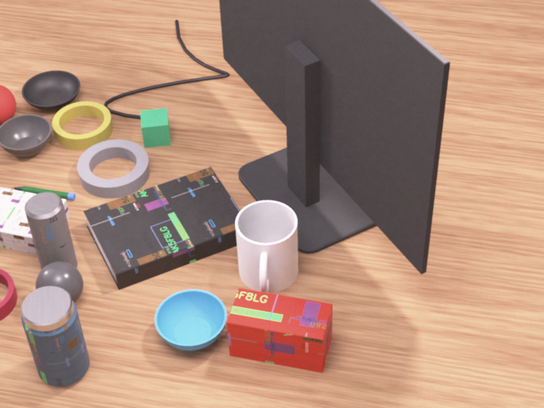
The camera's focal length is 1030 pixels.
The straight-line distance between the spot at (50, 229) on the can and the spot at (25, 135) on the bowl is 0.4 meters.
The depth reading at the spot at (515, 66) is 1.8 meters.
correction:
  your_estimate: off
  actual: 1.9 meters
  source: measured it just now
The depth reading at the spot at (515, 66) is 1.9 meters.
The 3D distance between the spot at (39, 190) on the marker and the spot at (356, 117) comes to 0.6 meters.
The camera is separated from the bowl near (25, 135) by 1.8 meters.
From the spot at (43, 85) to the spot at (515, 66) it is 0.9 meters.
